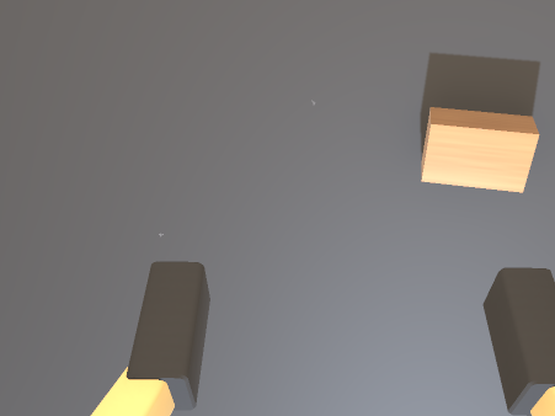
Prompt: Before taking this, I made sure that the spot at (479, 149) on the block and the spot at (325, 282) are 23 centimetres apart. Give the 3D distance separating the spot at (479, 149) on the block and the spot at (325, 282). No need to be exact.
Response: 23 centimetres

